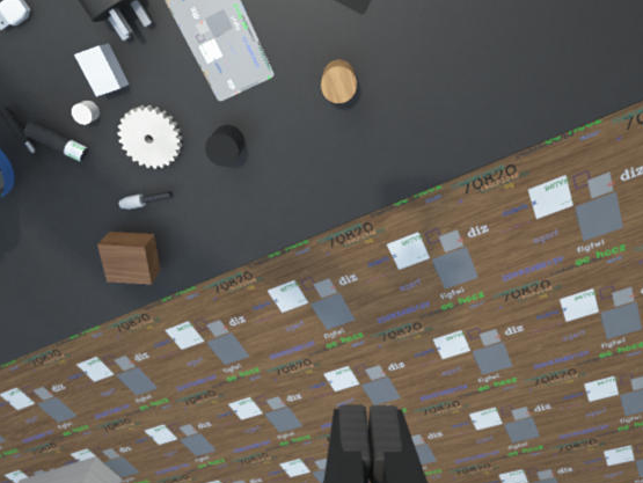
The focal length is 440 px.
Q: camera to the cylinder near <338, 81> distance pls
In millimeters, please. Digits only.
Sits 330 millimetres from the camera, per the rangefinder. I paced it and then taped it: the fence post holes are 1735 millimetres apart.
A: 330
